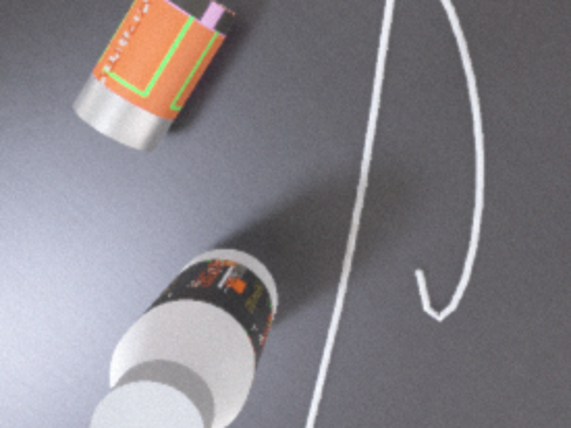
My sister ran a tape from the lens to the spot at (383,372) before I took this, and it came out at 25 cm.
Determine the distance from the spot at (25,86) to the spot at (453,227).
About 16 cm.
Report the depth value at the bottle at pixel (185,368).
About 17 cm.
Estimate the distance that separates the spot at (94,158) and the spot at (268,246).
About 7 cm.
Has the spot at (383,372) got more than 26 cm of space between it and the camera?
No.
